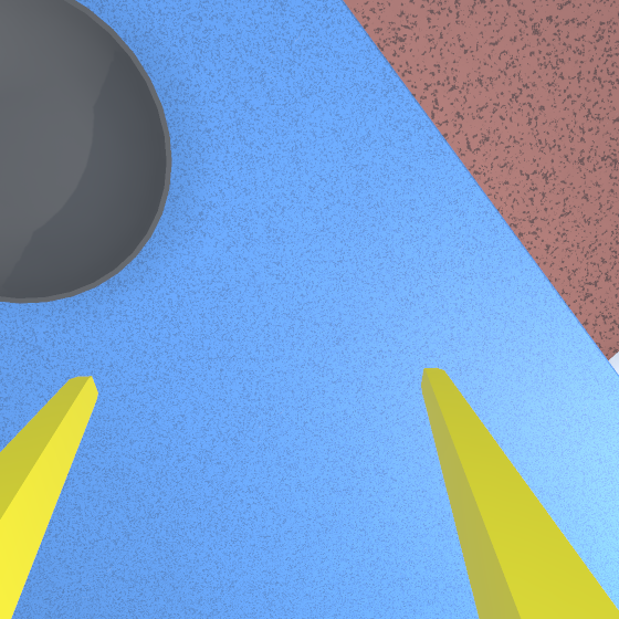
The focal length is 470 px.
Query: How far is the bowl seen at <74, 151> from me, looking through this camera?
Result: 29 centimeters
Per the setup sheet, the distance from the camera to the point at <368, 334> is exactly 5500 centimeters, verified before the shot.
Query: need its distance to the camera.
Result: That 5500 centimeters doesn't fit this picture. I'd estimate 35 centimeters.
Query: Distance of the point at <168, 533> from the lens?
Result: 36.1 centimeters
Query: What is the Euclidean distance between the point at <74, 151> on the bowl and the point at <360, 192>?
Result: 18.4 centimeters
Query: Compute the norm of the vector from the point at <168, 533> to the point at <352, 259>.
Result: 25 centimeters
